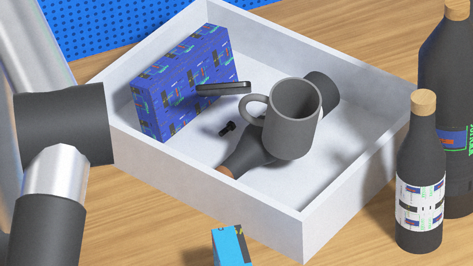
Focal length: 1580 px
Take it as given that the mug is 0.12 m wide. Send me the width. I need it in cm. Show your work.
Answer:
Actual size ≈ 12.0 cm (given)
No estimate is needed, so the answer is 12.0 cm.
